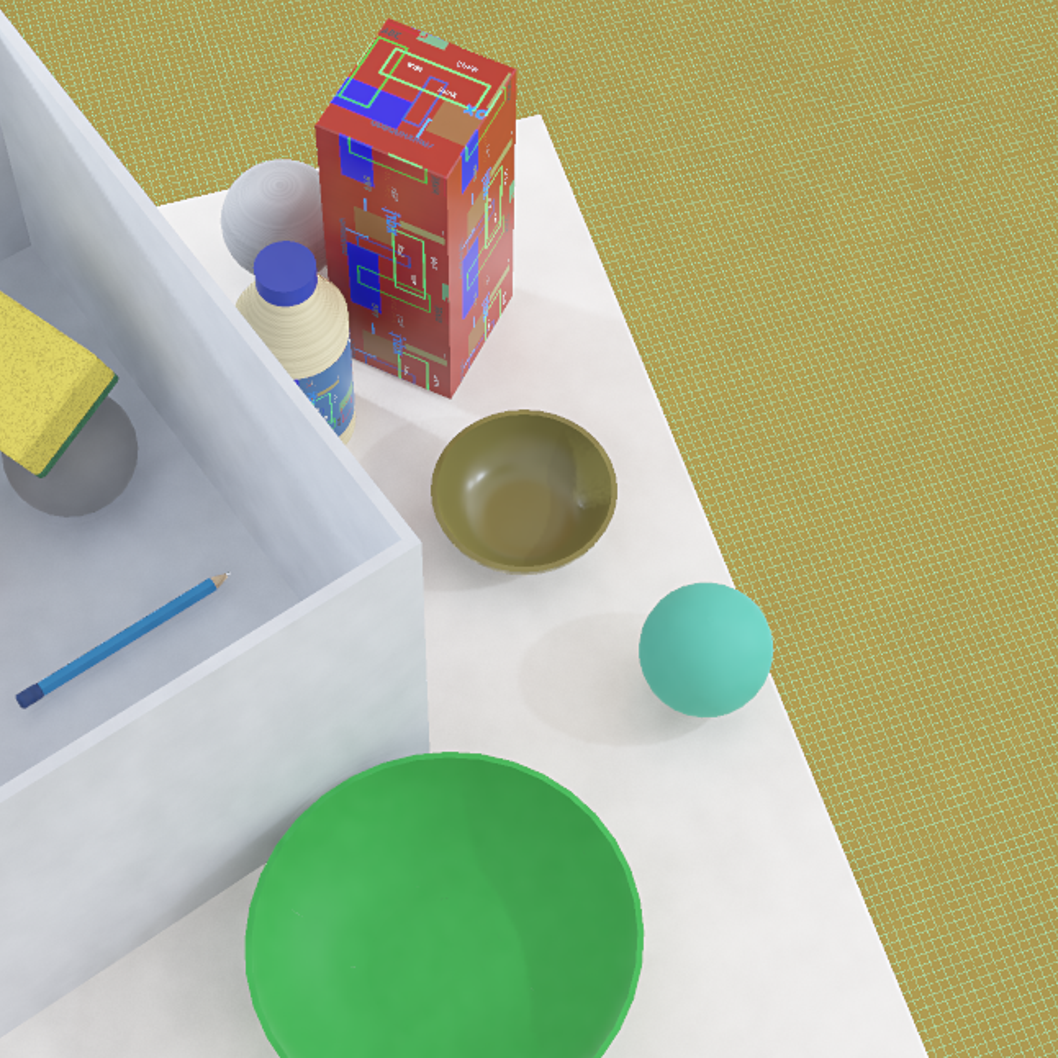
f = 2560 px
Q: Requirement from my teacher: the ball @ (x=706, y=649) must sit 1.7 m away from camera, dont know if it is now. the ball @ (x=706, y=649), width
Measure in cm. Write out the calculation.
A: Distance from the camera ≈ 125.1 cm
Opposite edges: (639, 650), (772, 650)
Span in pixels = 772 − 639 = 133 px
Actual span = distance from the camera × span in pixels ÷ focal length = 125.1 × 133 ÷ 2560 = 6.5 cm
